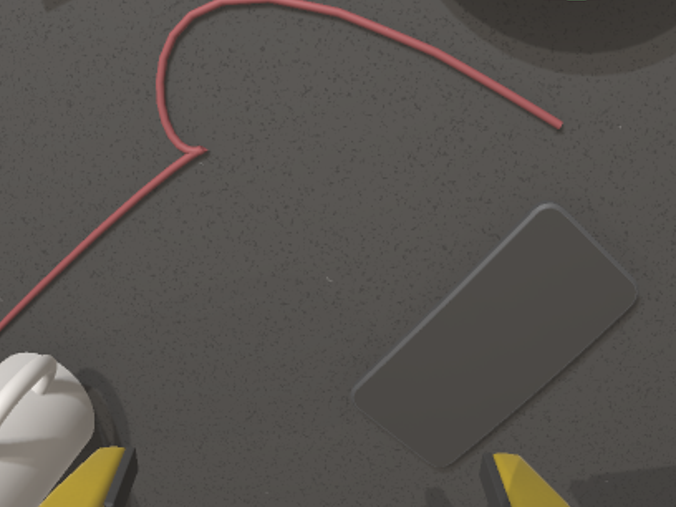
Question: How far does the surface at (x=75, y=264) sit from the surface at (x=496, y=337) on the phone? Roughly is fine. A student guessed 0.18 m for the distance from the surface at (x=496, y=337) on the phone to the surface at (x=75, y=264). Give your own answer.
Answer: 0.22 m

